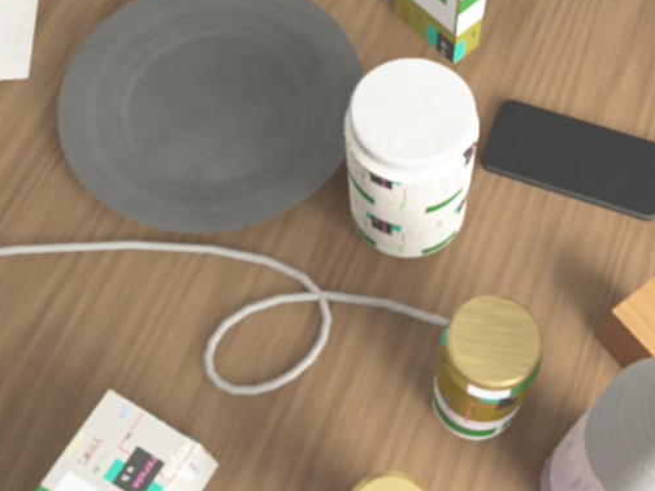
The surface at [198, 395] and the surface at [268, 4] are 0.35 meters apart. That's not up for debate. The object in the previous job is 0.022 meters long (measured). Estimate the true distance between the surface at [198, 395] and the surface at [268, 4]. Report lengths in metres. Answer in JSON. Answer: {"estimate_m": 0.35}
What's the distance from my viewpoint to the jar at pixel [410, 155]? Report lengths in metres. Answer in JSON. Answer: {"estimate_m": 0.551}
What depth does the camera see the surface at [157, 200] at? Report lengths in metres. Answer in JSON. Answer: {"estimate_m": 0.7}
